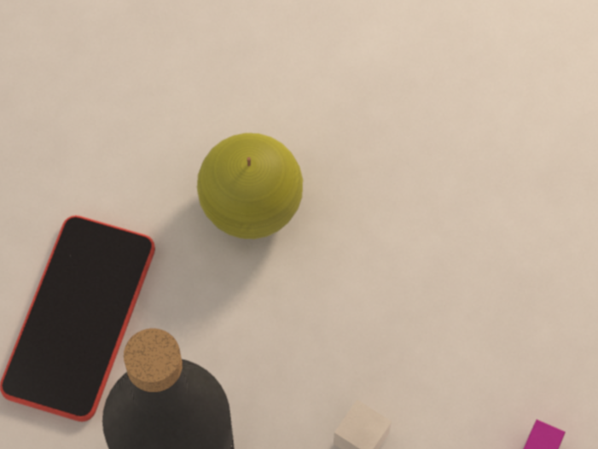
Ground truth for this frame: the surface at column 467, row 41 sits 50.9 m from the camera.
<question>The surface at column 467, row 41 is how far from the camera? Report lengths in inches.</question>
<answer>It looks closer to 50.9 inches, so I'd double-check that 50.9 m.</answer>
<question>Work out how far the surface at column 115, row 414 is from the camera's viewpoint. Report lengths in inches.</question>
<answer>37.6 inches</answer>
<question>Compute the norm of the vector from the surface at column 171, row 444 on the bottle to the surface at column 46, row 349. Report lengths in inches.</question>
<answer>10.5 inches</answer>
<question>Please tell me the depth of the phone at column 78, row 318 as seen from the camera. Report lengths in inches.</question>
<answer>46.9 inches</answer>
